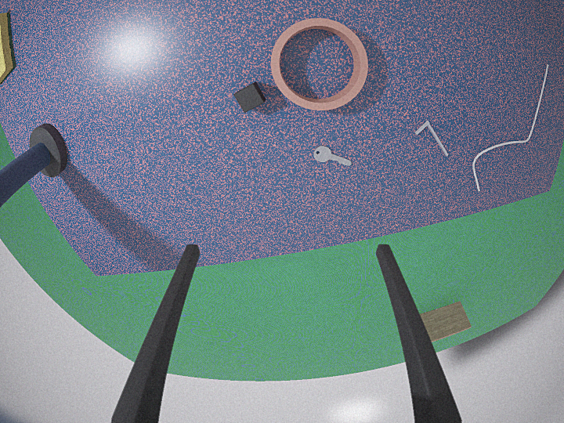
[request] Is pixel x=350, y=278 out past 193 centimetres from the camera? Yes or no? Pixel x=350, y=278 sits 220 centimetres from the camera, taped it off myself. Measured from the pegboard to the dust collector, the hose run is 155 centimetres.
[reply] yes
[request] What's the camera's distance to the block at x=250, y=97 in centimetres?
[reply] It's 27 centimetres away.
